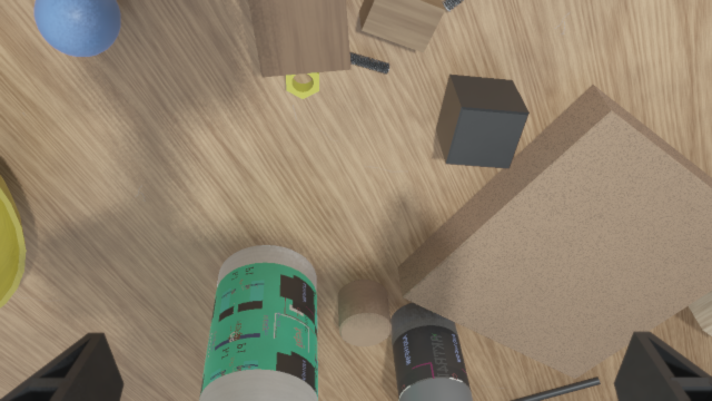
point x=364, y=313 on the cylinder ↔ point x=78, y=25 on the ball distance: 22.5 cm
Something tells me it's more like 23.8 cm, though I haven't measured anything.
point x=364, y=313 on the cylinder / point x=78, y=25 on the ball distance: 22.5 cm
